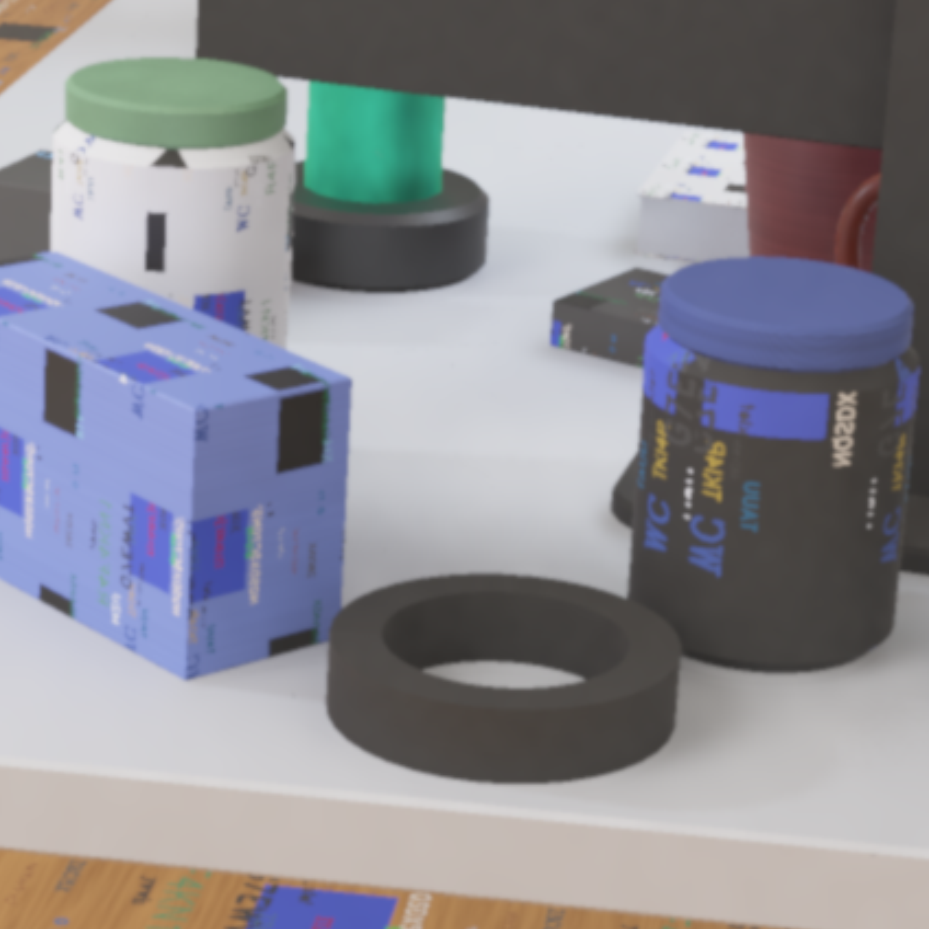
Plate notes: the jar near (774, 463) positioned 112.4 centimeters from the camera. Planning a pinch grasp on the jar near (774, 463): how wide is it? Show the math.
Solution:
Distance from the camera = 112.4 cm, as given
Edges: (637, 453), (908, 477)
Span in pixels = √((908 − 637)² + (477 − 453)²) = 272 px
Focal length ≈ 3510 px
True span = distance from the camera × span in pixels / focal length = 112.4 × 272 / 3510 = 8.7 cm
